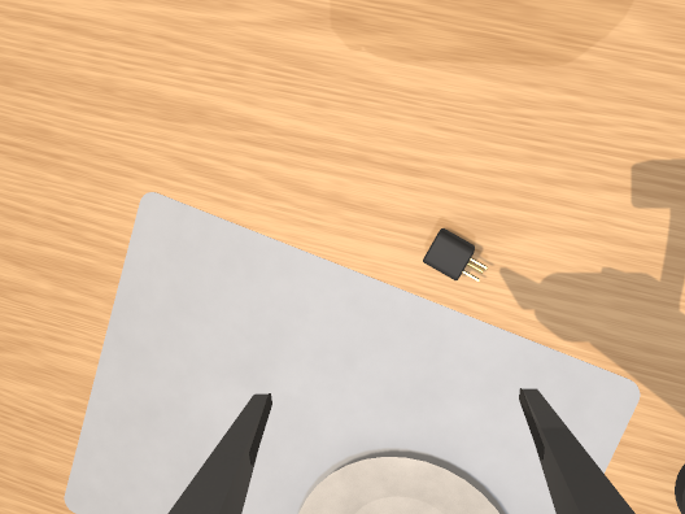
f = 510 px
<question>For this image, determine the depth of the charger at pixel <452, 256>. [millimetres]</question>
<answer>422 millimeters</answer>
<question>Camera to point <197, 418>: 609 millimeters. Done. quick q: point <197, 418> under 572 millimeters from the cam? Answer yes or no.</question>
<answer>no</answer>
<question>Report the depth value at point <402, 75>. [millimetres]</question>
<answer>485 millimeters</answer>
